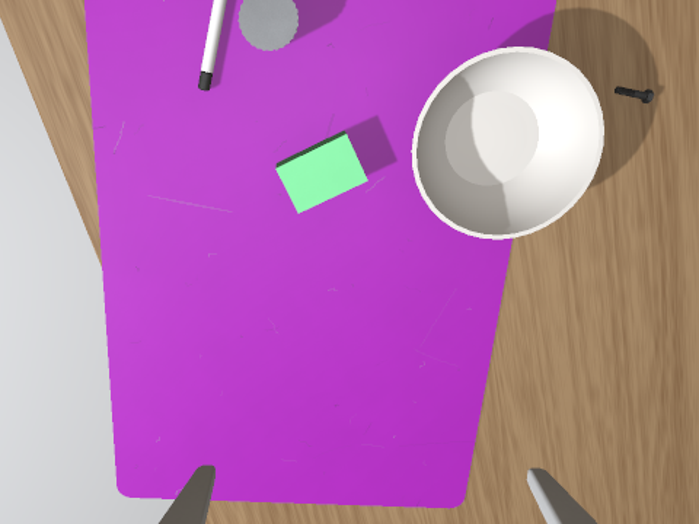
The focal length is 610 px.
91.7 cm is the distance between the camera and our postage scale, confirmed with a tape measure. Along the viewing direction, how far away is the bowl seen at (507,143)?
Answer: About 41.8 cm.
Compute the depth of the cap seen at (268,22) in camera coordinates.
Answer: About 35.9 cm.
